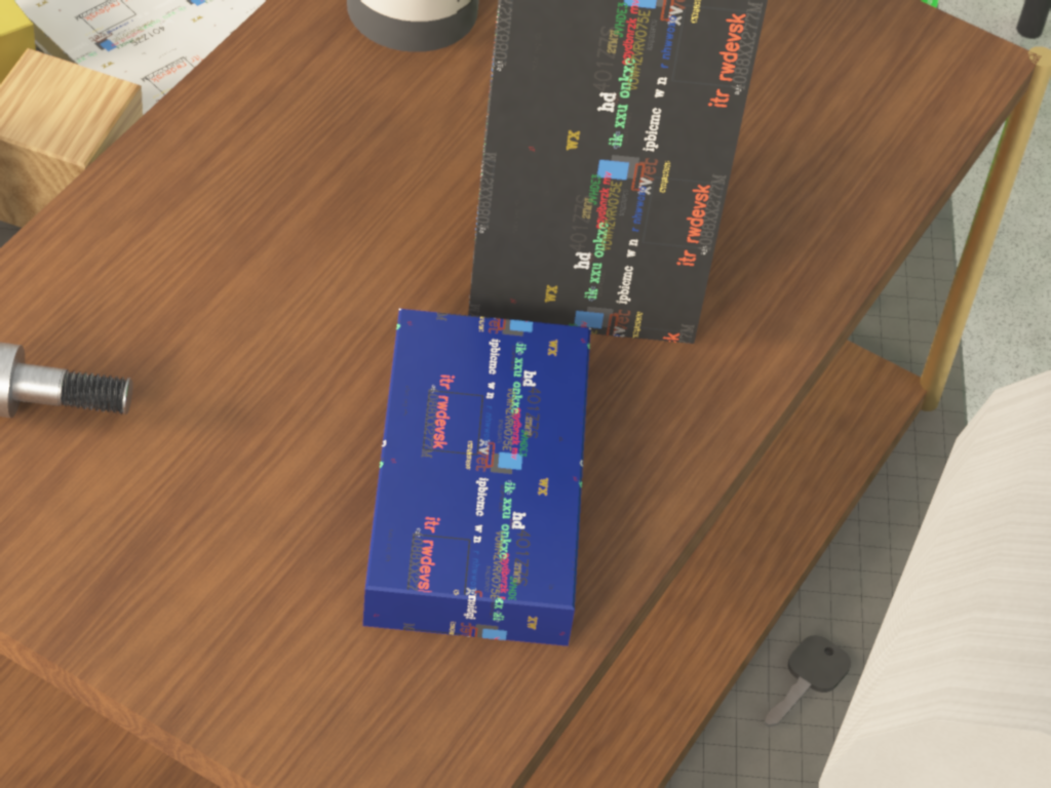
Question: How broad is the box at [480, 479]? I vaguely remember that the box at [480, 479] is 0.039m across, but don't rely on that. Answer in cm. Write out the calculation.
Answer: Depth ≈ 75.2 cm
Opposite edges: (380, 467), (581, 487)
Span in the image = √((581 − 380)² + (487 − 467)²) = 202 px
Focal length ≈ 2500 px
Physical span = depth × span in the image / focal length = 75.2 × 202 / 2500 = 6.1 cm
